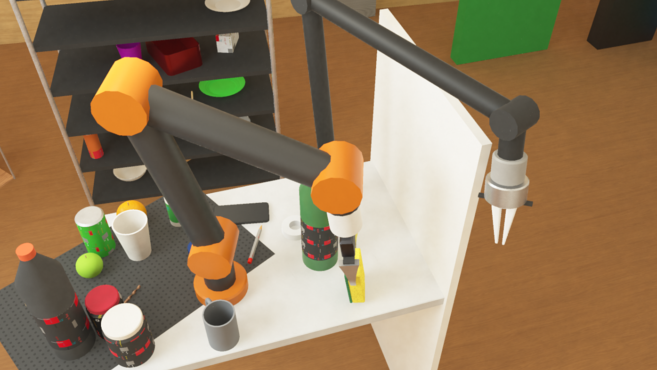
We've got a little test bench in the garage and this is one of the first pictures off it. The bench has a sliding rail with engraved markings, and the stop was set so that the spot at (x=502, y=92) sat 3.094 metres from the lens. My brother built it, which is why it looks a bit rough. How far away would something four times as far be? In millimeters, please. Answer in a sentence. It works out to 12376 millimeters.
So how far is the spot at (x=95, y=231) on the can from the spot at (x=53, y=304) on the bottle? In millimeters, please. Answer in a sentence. It comes to 279 millimeters.
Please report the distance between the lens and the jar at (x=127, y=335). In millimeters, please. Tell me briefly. 1149 millimeters.
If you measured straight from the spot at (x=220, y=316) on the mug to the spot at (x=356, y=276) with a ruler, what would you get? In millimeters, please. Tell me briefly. 302 millimeters
